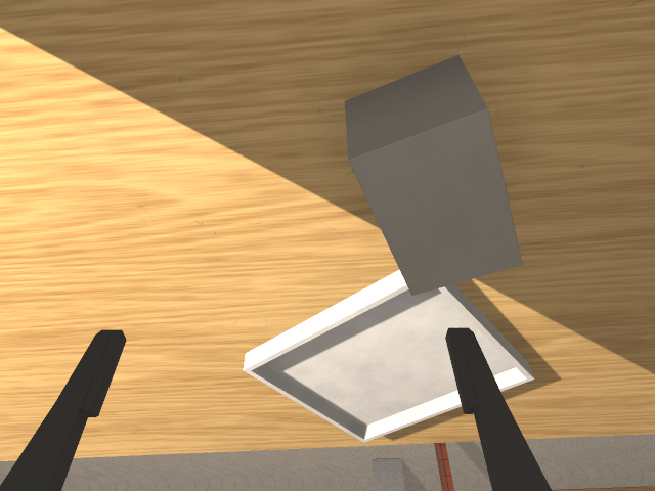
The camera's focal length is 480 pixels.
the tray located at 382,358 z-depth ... 14.6 inches
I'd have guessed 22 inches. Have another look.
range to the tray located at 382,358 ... 14.6 inches
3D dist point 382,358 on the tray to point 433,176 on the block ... 8.3 inches
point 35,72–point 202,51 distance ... 3.2 inches
